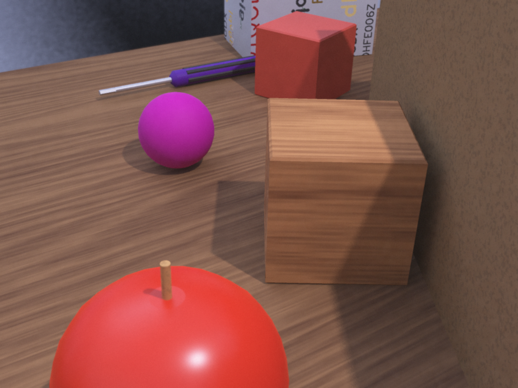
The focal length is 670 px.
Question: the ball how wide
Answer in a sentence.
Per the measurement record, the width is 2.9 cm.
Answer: The ball measures 2.9 cm across.

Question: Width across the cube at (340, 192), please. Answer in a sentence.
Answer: For the cube at (340, 192), the width is 4.5 cm.

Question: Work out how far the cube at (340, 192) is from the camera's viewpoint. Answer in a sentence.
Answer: The distance between the lens and the cube at (340, 192) is 19 cm.

